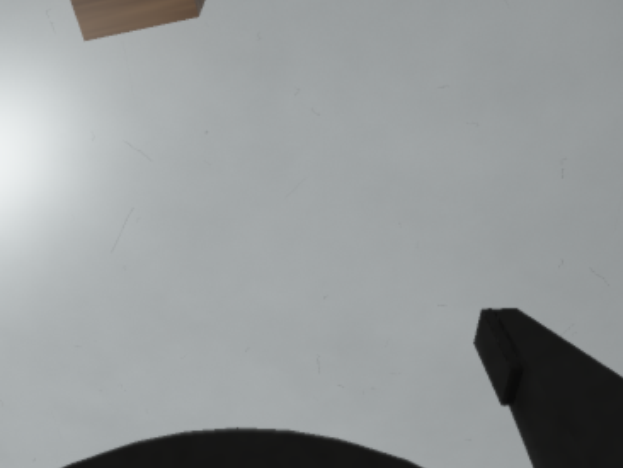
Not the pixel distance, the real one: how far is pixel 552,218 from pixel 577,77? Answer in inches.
roughly 2.4 inches
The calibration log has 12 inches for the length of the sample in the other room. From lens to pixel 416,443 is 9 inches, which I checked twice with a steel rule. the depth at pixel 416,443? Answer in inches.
9 inches
